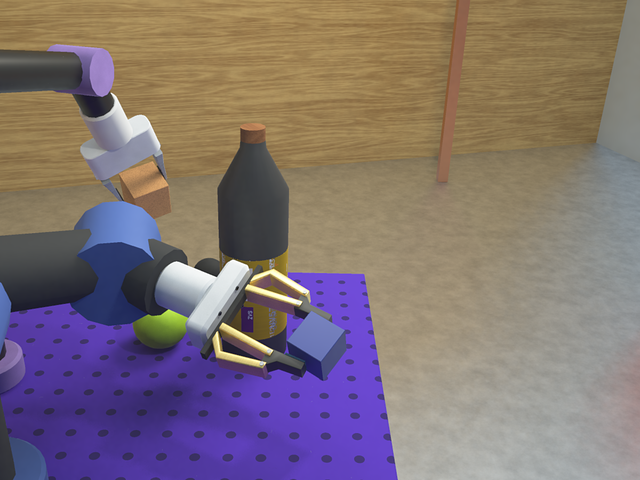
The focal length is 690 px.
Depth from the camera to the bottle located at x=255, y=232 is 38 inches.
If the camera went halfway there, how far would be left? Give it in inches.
19
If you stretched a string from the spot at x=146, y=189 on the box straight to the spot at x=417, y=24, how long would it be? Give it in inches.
130.5
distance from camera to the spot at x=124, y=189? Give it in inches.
55.4
